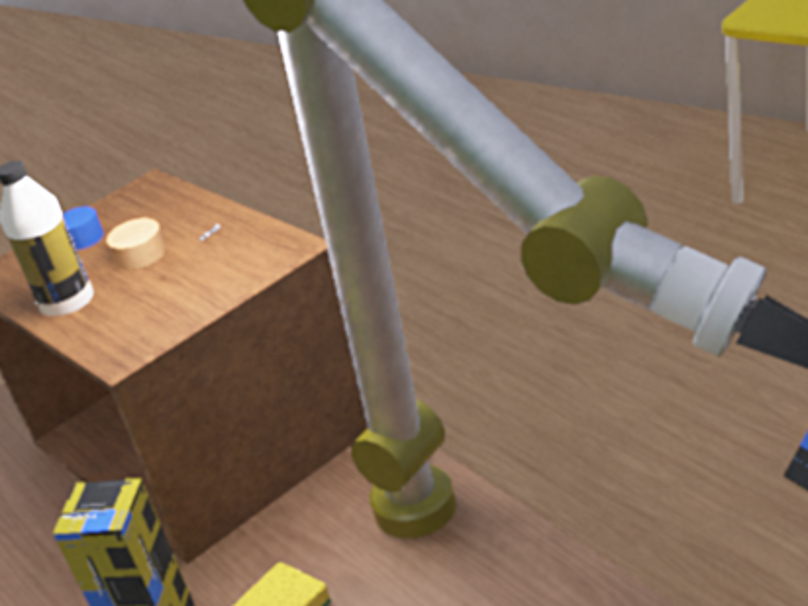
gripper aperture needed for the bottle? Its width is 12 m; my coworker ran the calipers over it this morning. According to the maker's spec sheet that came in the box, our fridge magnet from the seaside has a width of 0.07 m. About 0.06 m, going by the photo. Is 12 m a typo?
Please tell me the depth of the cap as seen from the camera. about 1.53 m
